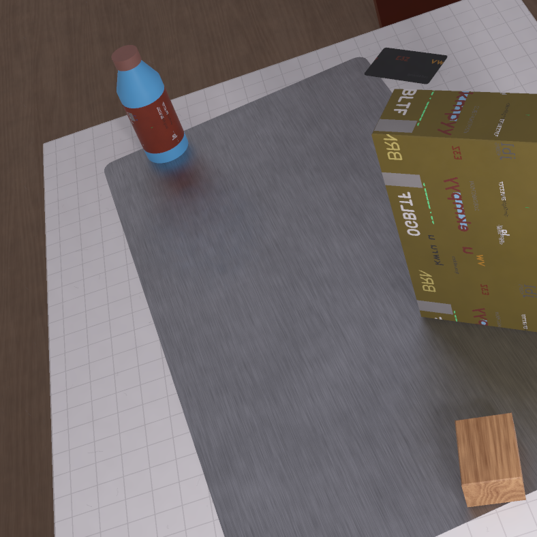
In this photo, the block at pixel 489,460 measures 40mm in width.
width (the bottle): 44mm
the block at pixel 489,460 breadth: 40mm
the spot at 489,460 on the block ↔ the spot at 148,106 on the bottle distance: 513mm
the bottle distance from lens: 1036mm
